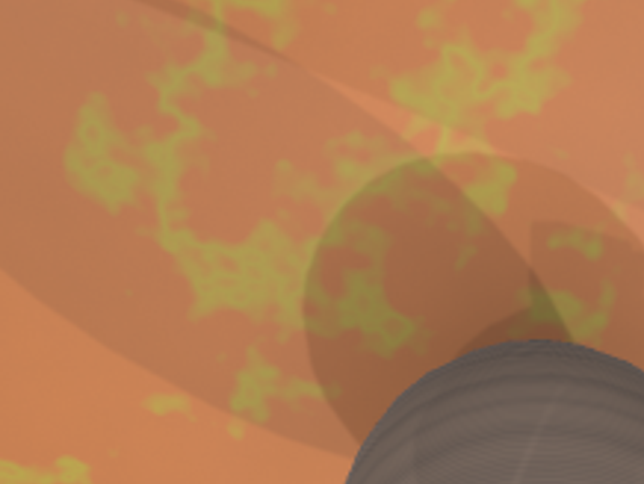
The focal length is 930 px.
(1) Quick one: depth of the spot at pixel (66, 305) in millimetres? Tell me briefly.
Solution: 189 millimetres from the camera.
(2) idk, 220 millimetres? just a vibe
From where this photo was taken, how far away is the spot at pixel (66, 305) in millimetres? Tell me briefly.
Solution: Maybe 189 millimetres.
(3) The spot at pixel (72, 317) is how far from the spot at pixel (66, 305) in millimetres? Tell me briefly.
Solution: It comes to 3 millimetres.
